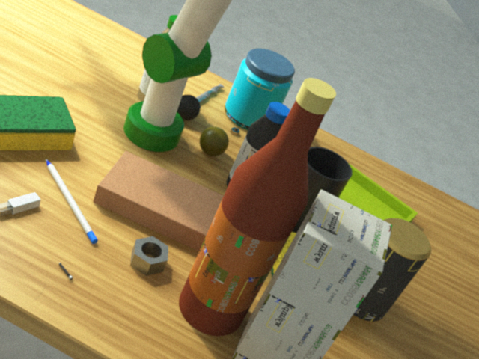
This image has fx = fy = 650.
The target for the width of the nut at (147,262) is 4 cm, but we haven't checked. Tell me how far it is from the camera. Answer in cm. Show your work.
Real size ≈ 3.9 cm
Opposite edges: (132, 250), (166, 261)
Apparent size = √((166 − 132)² + (261 − 250)²) = 36 px
Depth = focal length × real size ÷ apparent size = 650 × 3.9 ÷ 36 = 70.4 cm
